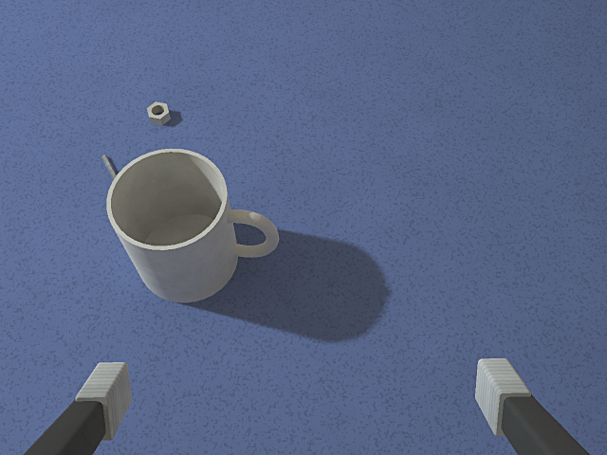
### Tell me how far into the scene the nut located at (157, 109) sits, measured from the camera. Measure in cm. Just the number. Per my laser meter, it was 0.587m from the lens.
58.7

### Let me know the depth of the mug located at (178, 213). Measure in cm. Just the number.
52.5

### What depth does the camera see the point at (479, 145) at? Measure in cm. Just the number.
57.7

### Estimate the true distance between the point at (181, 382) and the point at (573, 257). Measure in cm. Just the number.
35.4

